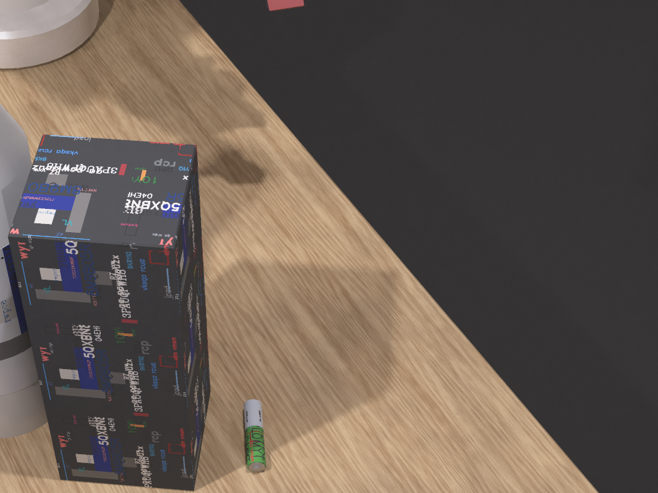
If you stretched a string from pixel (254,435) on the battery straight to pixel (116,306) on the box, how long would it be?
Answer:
Around 159 millimetres
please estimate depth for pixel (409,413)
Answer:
Around 744 millimetres
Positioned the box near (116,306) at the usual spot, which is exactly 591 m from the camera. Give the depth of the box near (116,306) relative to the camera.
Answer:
Roughly 591 millimetres. The 591 m figure must have the wrong number or unit.
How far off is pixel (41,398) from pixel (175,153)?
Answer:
Around 194 millimetres
